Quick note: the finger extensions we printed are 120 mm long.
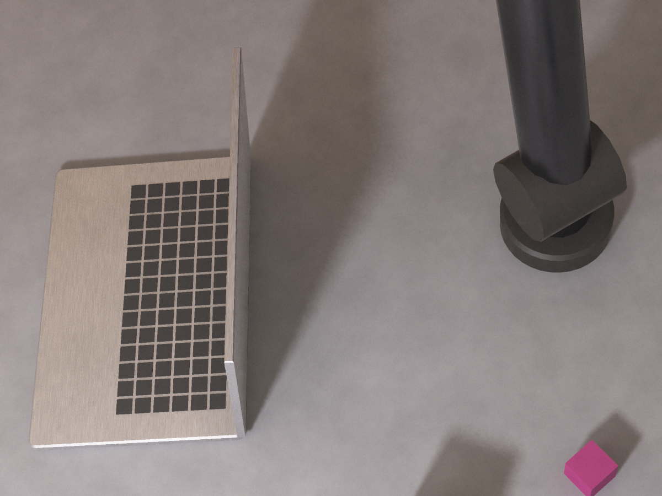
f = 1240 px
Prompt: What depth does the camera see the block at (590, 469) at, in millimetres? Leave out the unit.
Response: 1133

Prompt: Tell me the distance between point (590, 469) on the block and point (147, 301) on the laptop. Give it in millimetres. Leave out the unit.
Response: 479

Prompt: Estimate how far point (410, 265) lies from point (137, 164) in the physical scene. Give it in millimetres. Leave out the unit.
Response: 327

